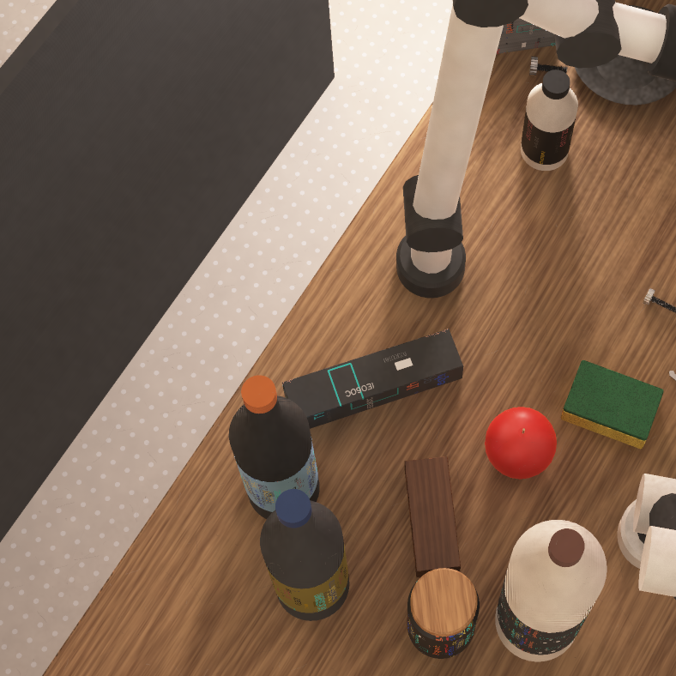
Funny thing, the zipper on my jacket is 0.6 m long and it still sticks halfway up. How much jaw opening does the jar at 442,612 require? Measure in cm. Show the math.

Depth: about 143.8 cm
Edge pixels: (407, 613), (478, 613)
Size in pixels = 478 - 407 = 71 px
Focal length: about 1500 px
Real size = depth * size in pixels / focal length = 143.8 * 71 / 1500 = 6.8 cm
